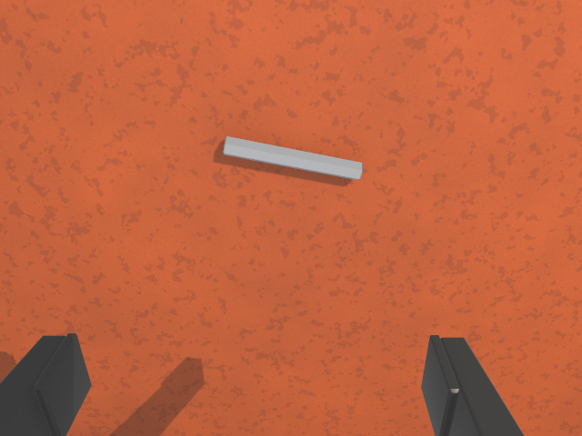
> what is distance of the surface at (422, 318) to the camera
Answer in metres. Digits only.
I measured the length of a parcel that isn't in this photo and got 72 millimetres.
0.209
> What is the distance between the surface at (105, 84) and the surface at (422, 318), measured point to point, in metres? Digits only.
0.161
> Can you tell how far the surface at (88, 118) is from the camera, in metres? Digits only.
0.162
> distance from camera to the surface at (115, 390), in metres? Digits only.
0.227
